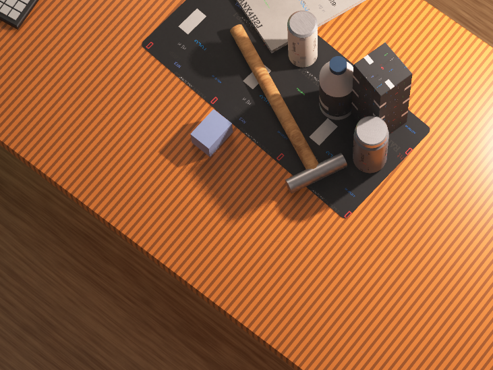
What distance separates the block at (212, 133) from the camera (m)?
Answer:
3.24m
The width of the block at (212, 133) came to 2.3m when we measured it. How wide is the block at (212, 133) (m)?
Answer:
2.3m can't be right. It looks like about 0.07m.
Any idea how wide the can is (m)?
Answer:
0.05m
